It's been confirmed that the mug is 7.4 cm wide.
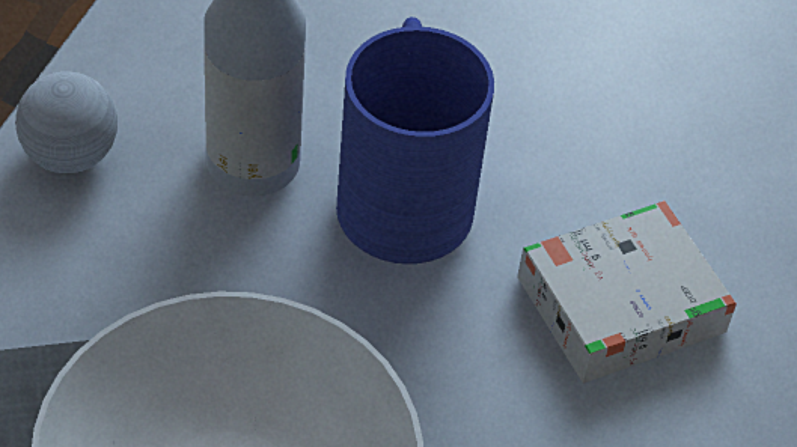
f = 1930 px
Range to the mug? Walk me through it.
Actual span = 7.4 cm (given)
Endpoints: (342, 130), (482, 152)
Apparent span = √((482 − 342)² + (152 − 130)²) = 142 px
Depth = focal length × actual span ÷ apparent span = 1930 × 7.4 ÷ 142 = 100.6 cm
